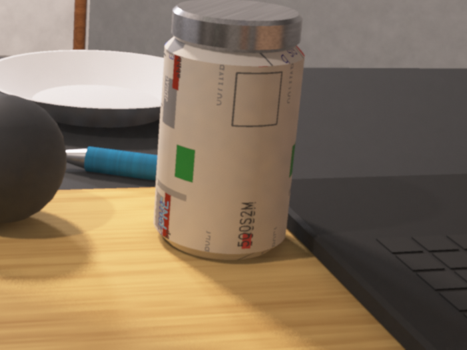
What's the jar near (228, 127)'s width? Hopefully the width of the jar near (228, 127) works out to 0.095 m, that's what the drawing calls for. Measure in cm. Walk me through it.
Distance ≈ 45.6 cm
Endpoints: (160, 124), (296, 134)
Span in pixels = √((296 - 160)² + (134 - 124)²) = 136 px
Focal length ≈ 940 px
Real span = distance · span in pixels / focal length = 45.6 · 136 / 940 = 6.6 cm
